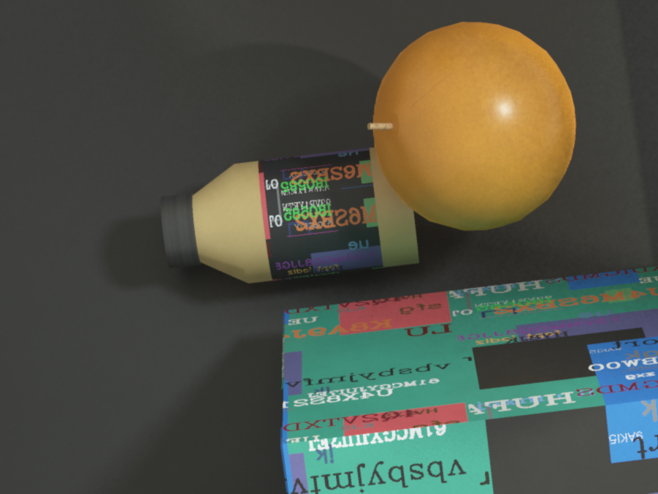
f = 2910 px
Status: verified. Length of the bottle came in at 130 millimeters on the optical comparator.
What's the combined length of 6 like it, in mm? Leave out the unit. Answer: 780
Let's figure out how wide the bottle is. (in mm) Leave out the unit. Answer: 64
